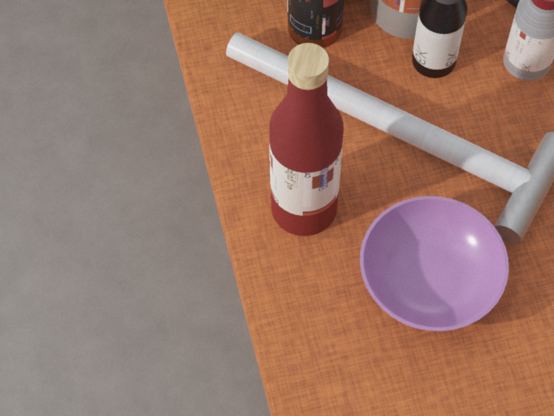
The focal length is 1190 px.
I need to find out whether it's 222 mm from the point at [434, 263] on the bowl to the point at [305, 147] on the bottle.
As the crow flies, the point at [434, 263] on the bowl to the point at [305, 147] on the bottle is 188 mm.
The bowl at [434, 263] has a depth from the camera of 1050 mm.
